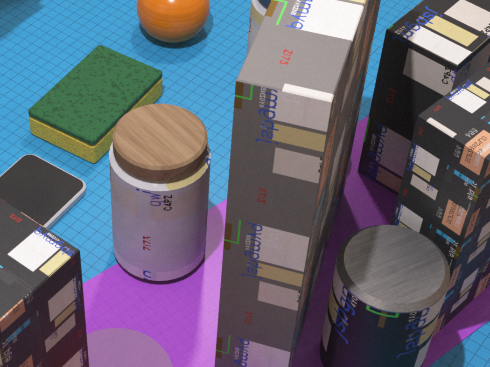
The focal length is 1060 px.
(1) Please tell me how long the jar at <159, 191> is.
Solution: 5.5 in
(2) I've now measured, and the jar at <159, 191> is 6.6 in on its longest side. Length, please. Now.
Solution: 6.6 in
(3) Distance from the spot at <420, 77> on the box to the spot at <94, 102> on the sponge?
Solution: 13.5 in
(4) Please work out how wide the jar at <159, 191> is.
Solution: 3.4 in
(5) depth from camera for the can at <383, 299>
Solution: 32.3 in
